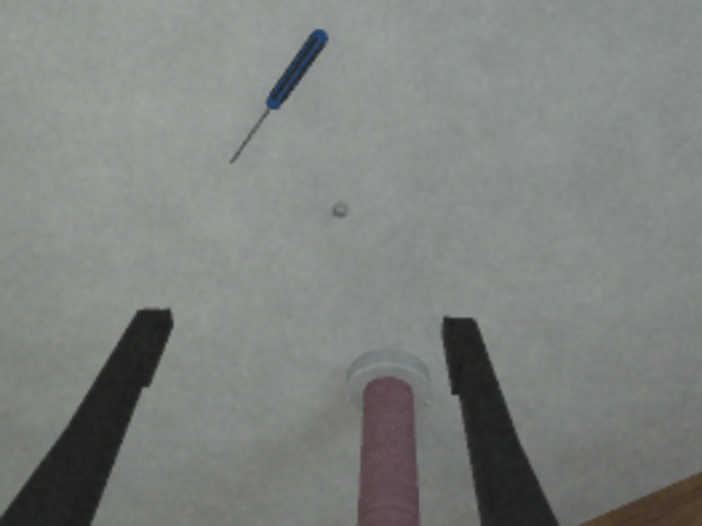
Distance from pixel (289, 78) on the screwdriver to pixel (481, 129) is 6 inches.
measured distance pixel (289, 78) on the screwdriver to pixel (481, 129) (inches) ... 6
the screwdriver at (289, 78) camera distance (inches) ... 15
